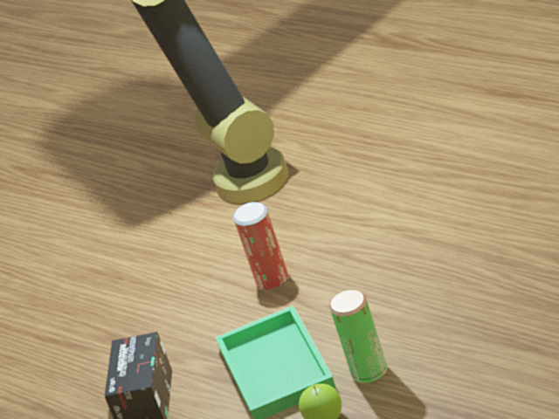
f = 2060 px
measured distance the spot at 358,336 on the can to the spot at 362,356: 4 cm
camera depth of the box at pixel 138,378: 293 cm
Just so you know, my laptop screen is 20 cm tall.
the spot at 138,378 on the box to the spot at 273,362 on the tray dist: 20 cm
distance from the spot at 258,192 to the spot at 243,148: 8 cm
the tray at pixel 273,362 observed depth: 299 cm
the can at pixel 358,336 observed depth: 285 cm
